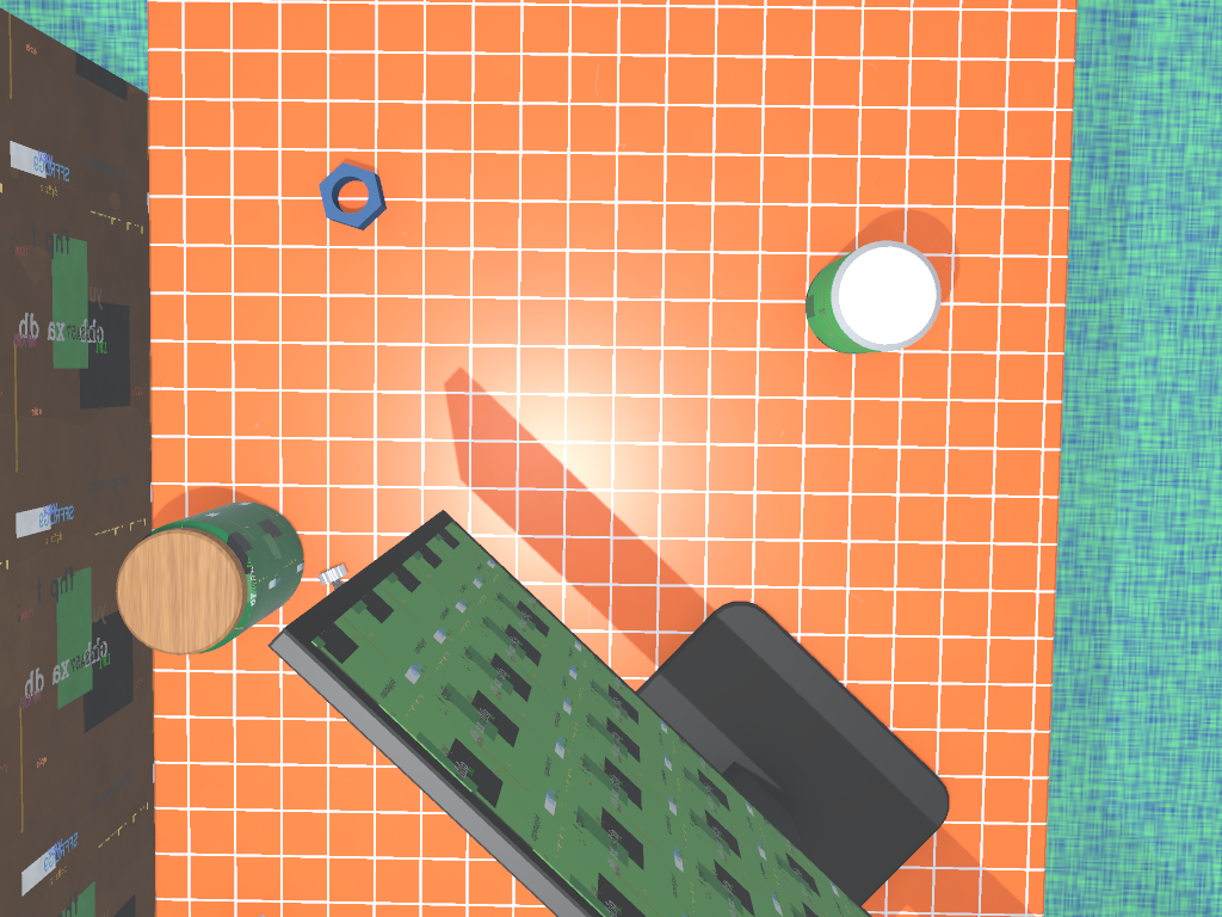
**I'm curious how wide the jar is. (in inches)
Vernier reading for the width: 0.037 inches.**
That 0.037 inches doesn't fit this picture. I'd estimate 3.1 inches.

